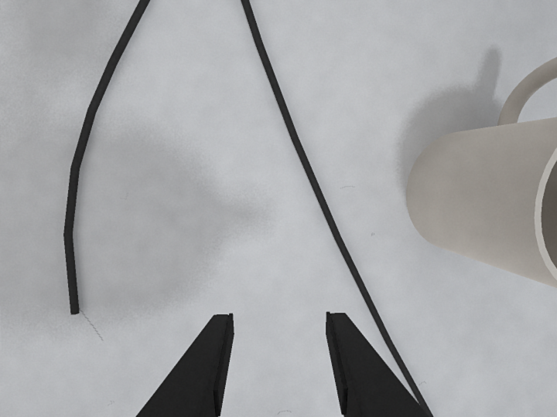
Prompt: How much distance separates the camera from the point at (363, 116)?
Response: About 21.8 centimetres from the camera.

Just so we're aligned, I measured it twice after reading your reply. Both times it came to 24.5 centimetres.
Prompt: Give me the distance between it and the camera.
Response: 24.5 centimetres.

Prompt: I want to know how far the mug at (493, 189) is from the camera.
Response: Depth: 17.8 centimetres.

